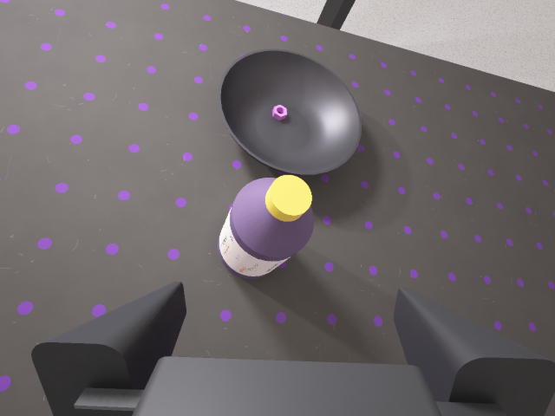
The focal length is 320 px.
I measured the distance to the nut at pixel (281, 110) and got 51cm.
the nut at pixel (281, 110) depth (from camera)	51cm
